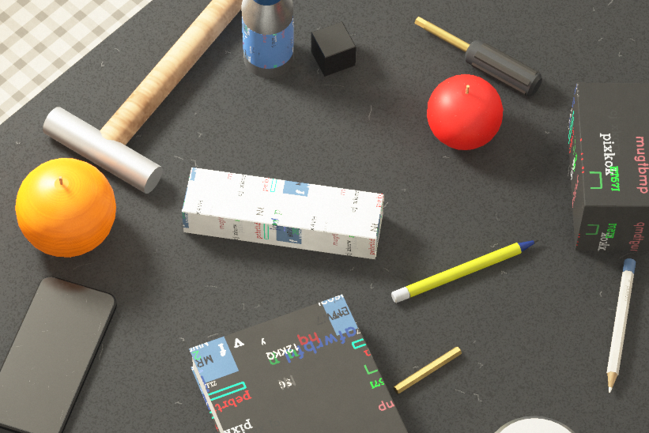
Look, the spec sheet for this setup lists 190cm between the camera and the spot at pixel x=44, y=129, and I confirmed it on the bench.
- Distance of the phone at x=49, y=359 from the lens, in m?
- About 1.8 meters
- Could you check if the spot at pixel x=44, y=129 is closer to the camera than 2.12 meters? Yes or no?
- Yes
